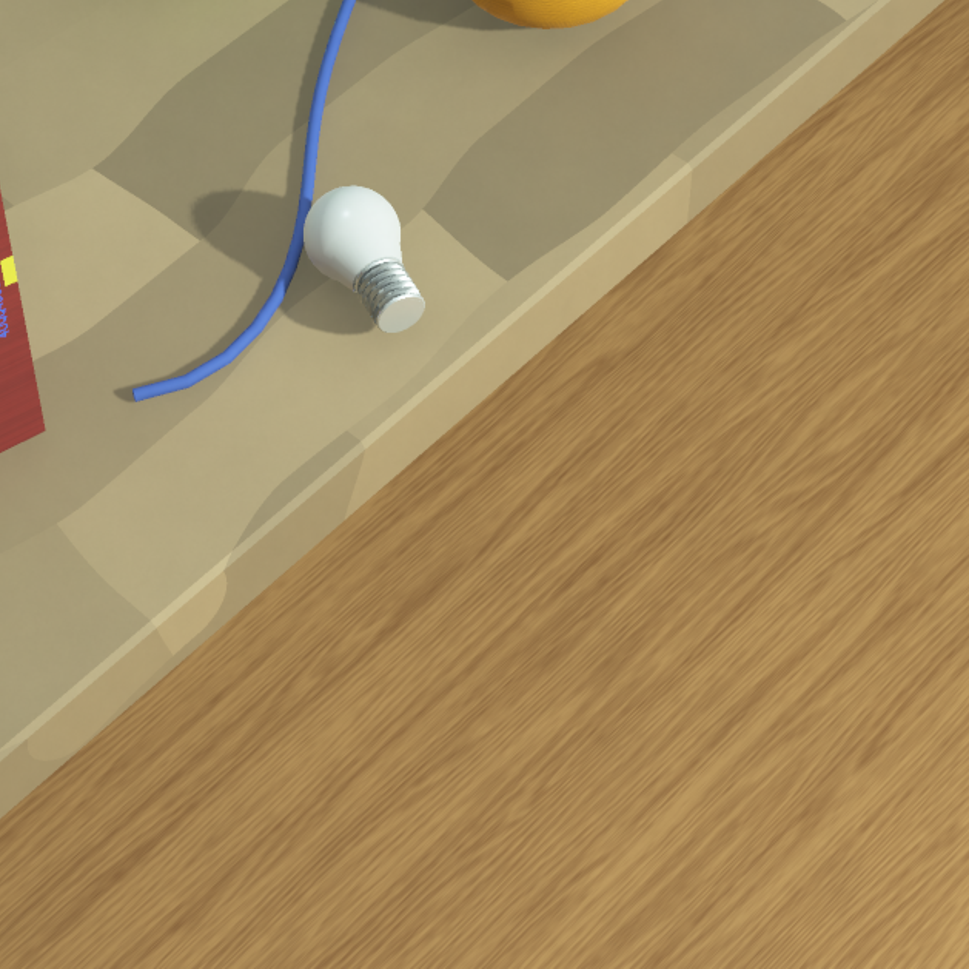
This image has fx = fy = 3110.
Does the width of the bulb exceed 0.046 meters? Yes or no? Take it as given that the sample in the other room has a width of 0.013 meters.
no
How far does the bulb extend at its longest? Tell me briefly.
close to 0.048 meters
